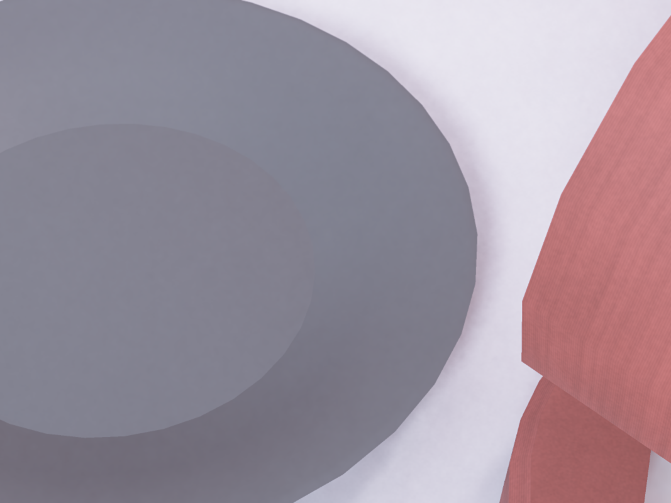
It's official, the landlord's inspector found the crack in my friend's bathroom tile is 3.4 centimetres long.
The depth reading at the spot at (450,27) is 43.6 centimetres.
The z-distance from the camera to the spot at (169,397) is 33.5 centimetres.
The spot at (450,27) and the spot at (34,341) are 17.2 centimetres apart.
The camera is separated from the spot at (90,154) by 38.7 centimetres.
